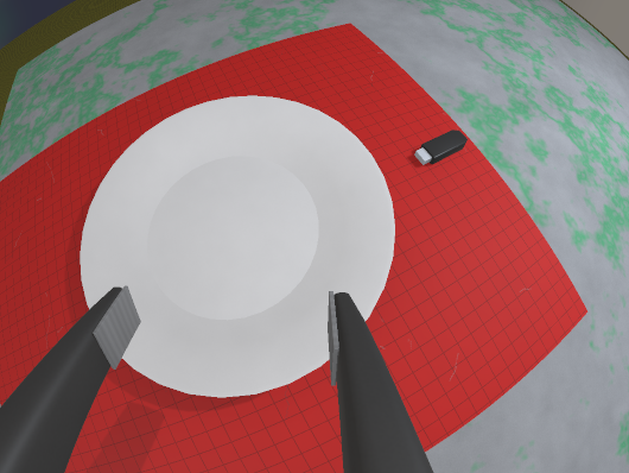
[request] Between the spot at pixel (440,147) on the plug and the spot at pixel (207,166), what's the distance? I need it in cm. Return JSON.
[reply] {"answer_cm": 17.1}
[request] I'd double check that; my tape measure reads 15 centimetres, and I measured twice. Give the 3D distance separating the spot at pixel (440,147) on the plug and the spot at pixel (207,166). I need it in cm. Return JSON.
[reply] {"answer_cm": 15}
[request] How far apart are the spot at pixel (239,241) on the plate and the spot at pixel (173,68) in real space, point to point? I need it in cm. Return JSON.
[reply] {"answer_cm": 18.7}
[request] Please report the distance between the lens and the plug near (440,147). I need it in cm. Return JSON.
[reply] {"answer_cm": 19.6}
